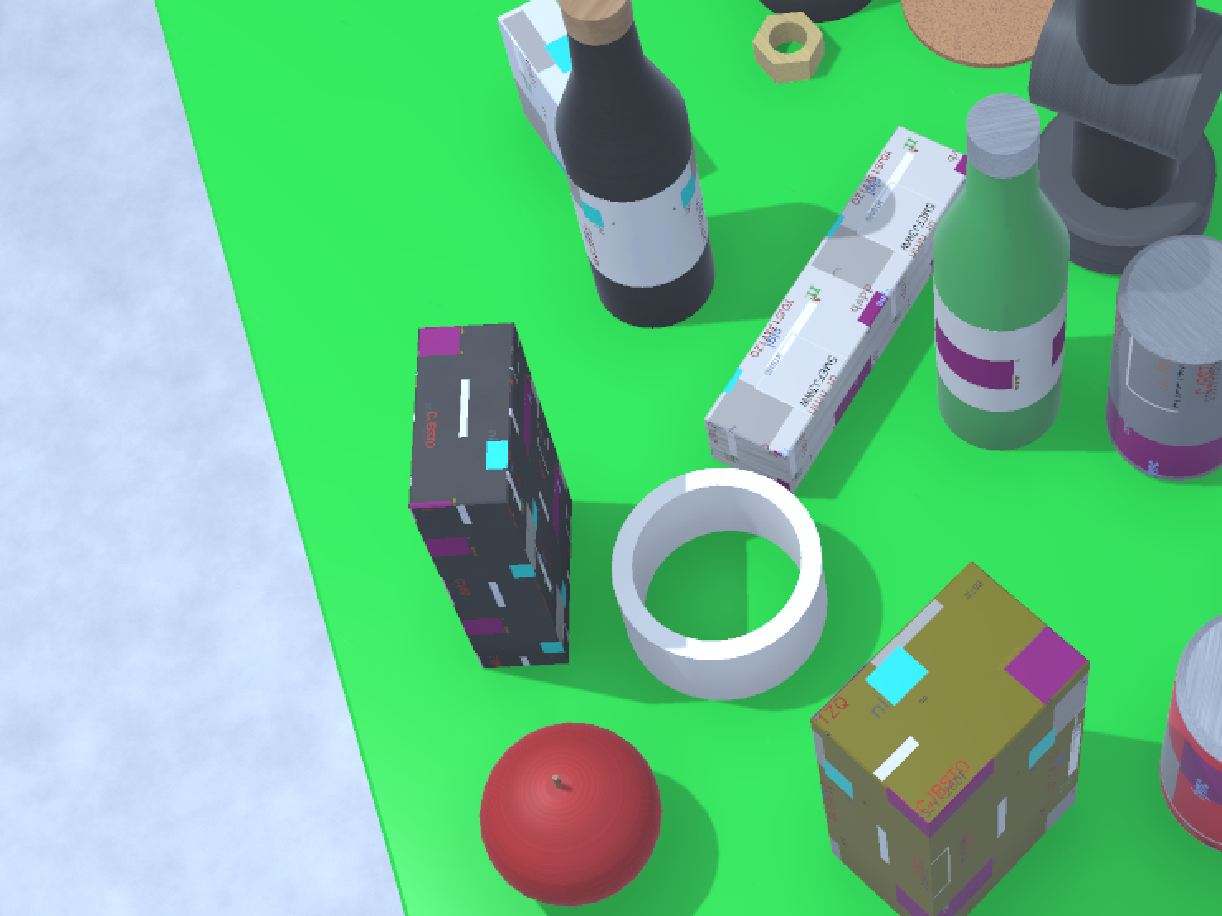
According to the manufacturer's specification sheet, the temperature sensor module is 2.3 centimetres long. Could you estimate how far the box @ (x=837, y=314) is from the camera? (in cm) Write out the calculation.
Real size: about 19.2 cm
Edges: (740, 469), (944, 146)
Size in the image = sqrt((944 - 740)^2 + (469 - 146)^2) = 382 px
Focal length: about 2470 px
Distance from the camera = focal length * real size / size in the image = 2470 * 19.2 / 382 = 124.1 cm
